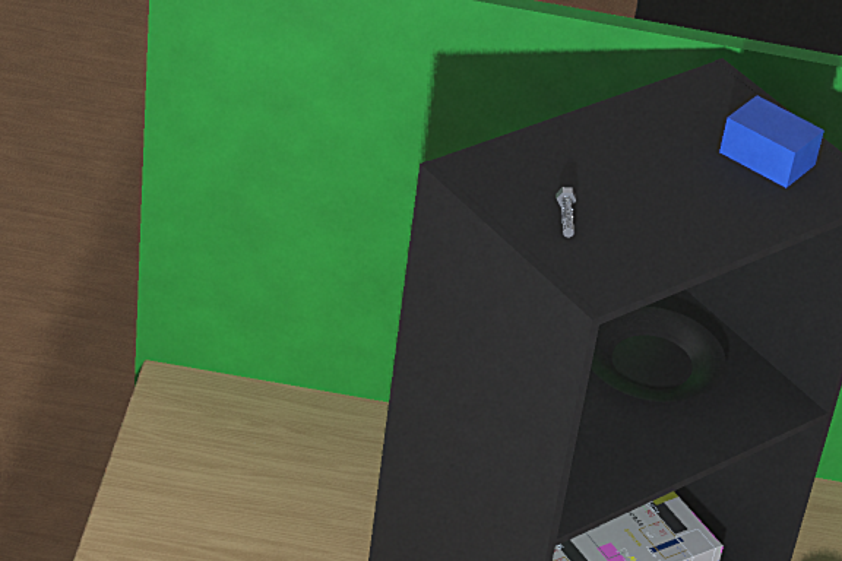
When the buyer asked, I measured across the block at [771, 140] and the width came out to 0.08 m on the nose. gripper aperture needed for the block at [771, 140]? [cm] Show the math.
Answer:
True span ≈ 8.0 cm (as stated)
No estimate is needed, so the answer is 8.0 cm.
